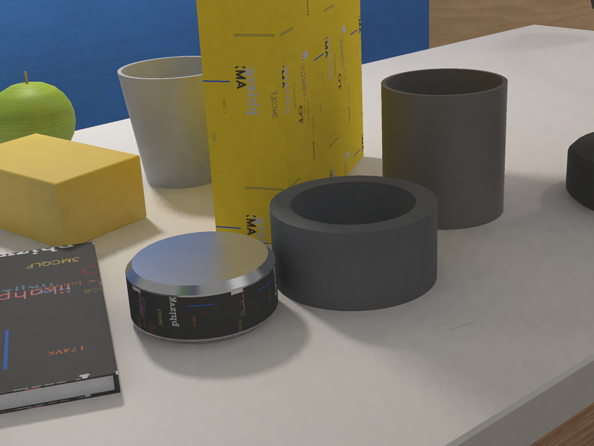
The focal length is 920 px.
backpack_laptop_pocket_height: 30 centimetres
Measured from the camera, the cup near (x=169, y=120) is 71.5 centimetres away.
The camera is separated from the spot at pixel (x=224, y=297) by 48.6 centimetres.
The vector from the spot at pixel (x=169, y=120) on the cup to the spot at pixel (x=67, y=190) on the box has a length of 12.2 centimetres.
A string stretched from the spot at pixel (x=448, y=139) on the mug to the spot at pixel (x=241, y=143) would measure 13.7 centimetres.
